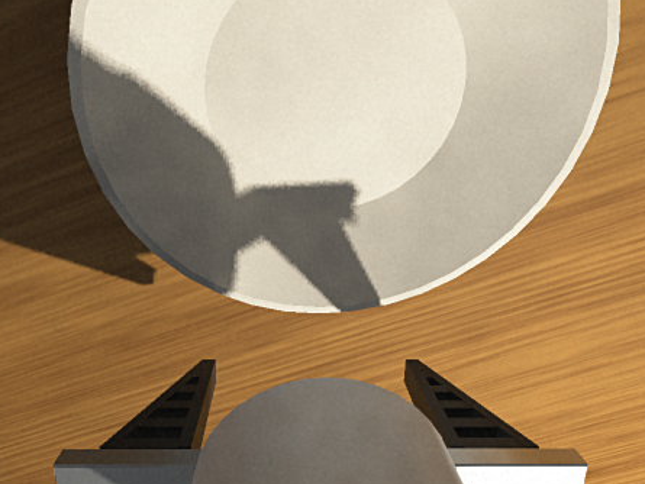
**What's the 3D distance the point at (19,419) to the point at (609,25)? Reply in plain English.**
The segment joining the point at (19,419) and the point at (609,25) has a length of 274 mm.

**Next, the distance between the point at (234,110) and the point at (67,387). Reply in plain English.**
Measured point to point, the point at (234,110) and the point at (67,387) are 155 mm apart.

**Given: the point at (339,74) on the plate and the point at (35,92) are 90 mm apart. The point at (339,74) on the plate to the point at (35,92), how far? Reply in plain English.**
The direct distance between the point at (339,74) on the plate and the point at (35,92) works out to 90 mm.

